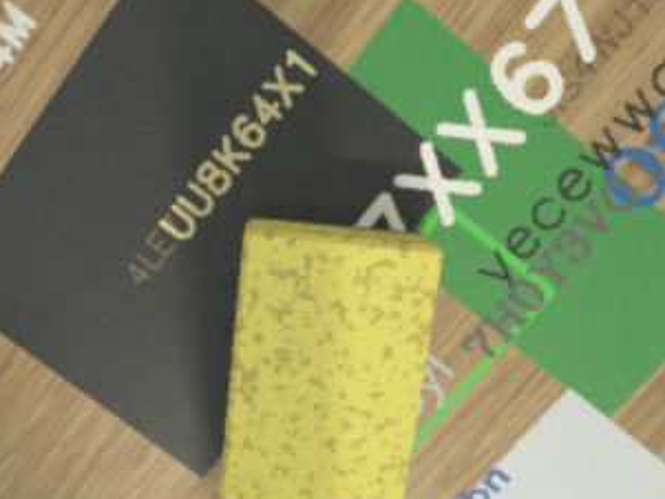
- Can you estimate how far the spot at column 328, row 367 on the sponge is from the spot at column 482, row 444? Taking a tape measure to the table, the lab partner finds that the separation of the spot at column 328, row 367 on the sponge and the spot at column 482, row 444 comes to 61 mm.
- Taking depth into account, the spot at column 328, row 367 on the sponge and the spot at column 482, row 444 are 61 mm apart.
